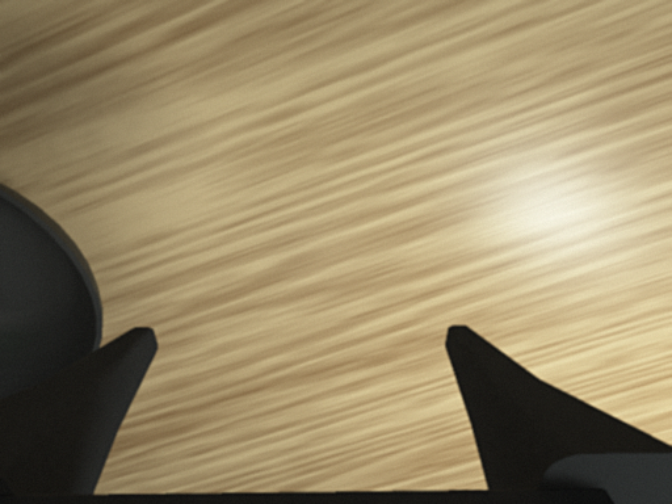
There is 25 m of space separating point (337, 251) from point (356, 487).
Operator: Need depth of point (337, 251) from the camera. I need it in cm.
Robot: 22.4 centimetres
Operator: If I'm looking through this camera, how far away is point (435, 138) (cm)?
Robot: 19.6 centimetres
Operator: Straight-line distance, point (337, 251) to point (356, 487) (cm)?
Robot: About 25.2 centimetres, going by the photo. Is 25 m a typo?
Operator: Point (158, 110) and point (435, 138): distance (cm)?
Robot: 14.5 centimetres
